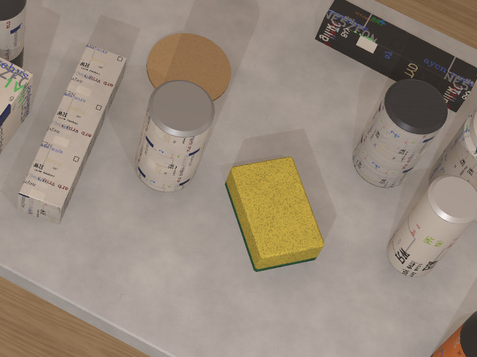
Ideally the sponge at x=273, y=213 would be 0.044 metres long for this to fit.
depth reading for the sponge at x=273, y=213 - 1.164 metres
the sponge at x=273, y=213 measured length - 0.112 metres
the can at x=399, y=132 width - 0.064 metres
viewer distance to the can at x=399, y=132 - 1.144 metres
